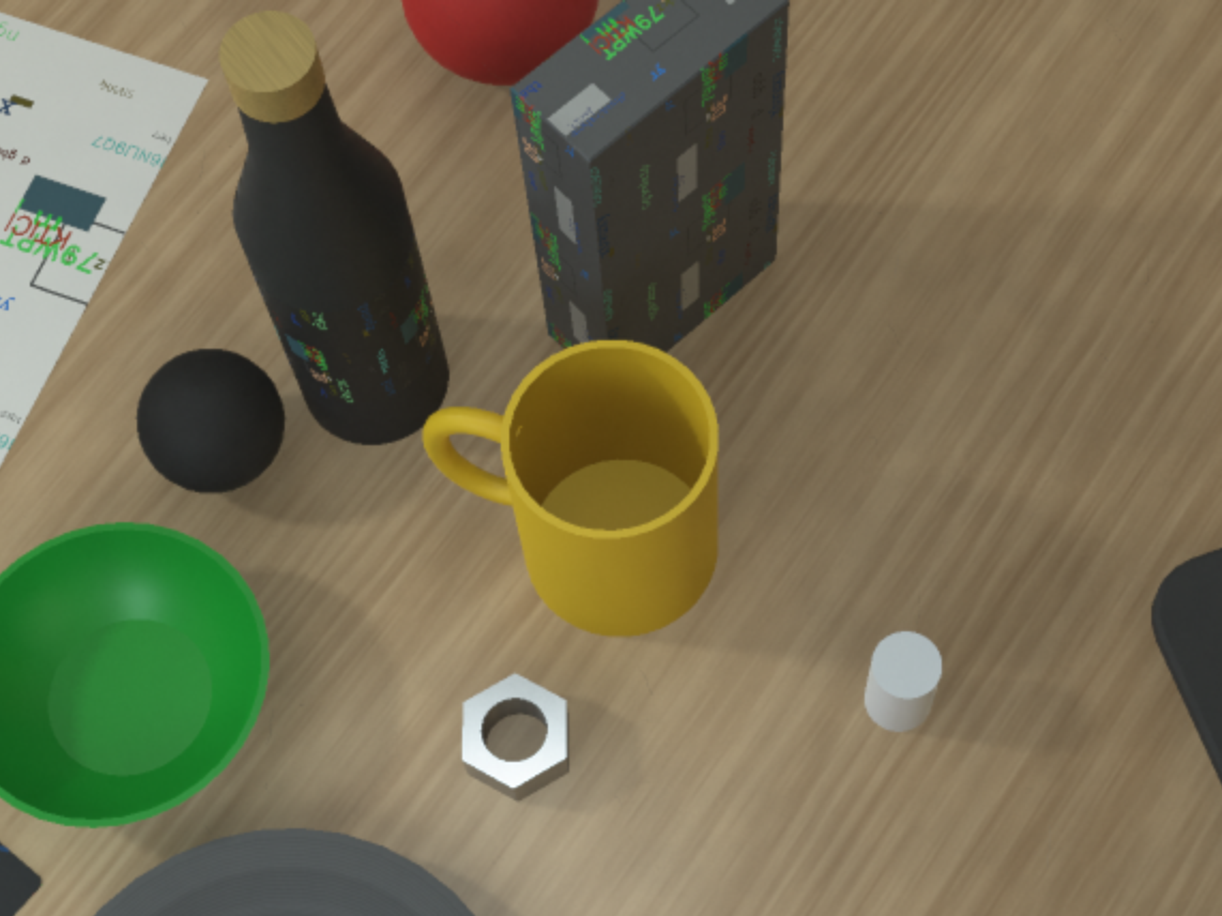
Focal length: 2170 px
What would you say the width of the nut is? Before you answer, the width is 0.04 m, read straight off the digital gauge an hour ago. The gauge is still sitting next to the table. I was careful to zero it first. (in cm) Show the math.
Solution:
Physical size ≈ 4.0 cm (as stated)
Answer: 4.0 cm
